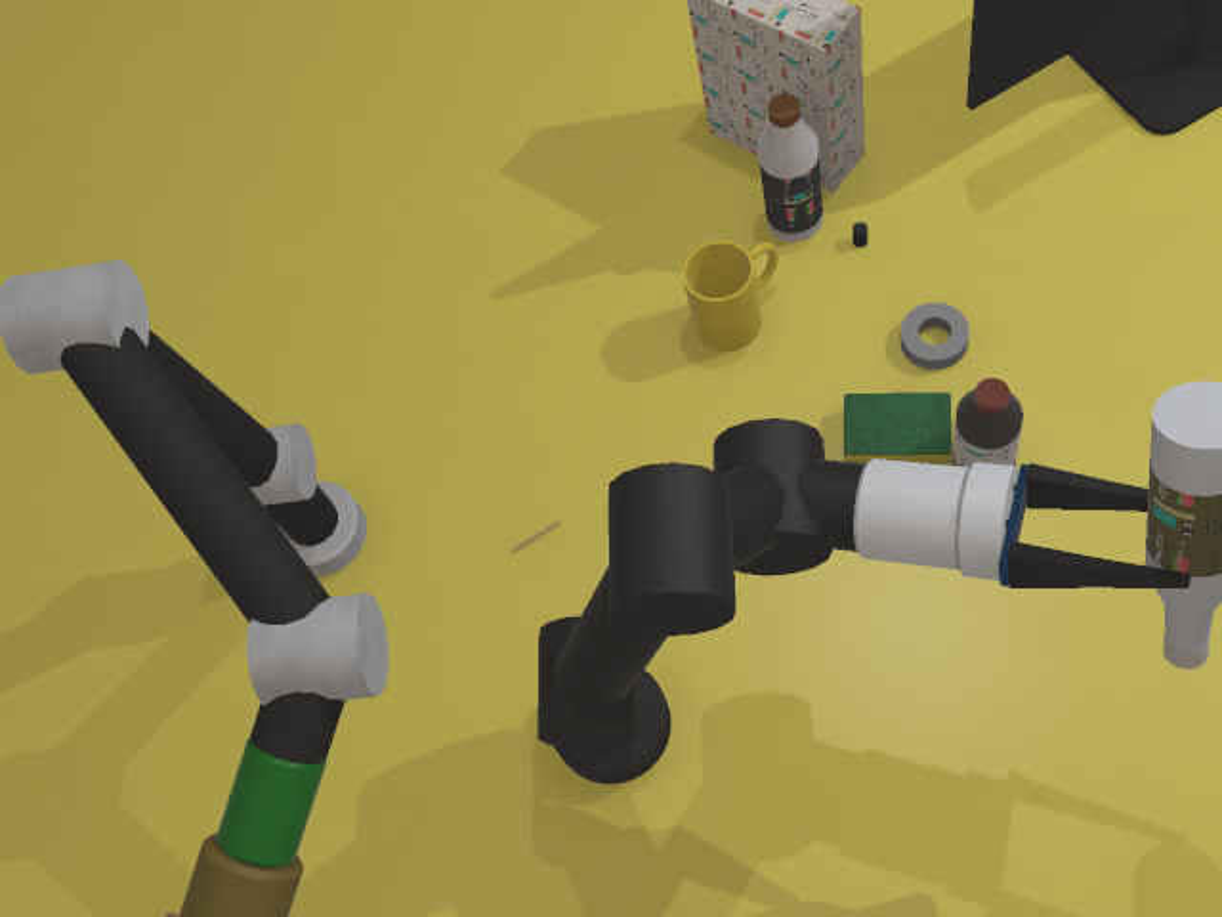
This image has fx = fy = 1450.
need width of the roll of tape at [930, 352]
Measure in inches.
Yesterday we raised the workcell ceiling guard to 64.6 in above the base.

roughly 2.5 in

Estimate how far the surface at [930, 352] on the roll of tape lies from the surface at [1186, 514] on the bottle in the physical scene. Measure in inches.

roughly 21 in

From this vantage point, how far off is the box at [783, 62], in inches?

roughly 55.1 in

